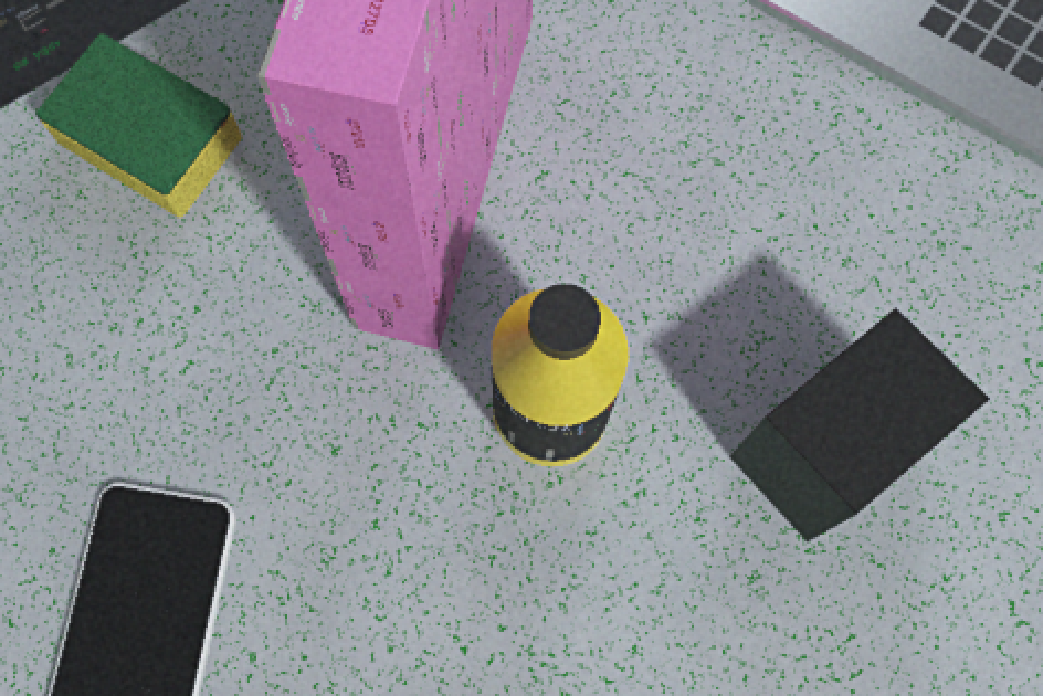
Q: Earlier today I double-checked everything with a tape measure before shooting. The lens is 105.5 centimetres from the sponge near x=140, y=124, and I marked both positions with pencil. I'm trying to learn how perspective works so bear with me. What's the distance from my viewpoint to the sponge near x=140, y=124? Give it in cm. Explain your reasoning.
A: Depth ≈ 105.5 cm, as given
Answer: 105.5 cm
